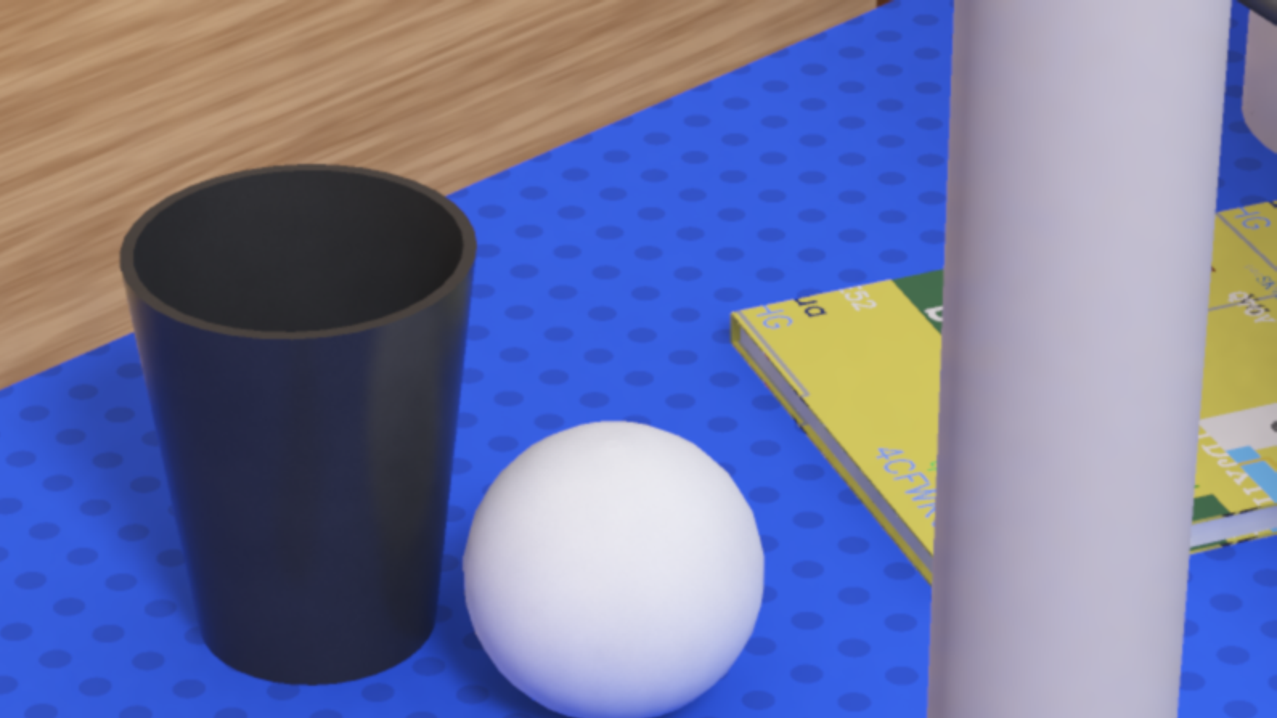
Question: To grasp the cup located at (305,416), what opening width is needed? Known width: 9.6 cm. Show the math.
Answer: True span ~ 9.6 cm (given)
There's nothing to calculate: the width is 9.6 cm.
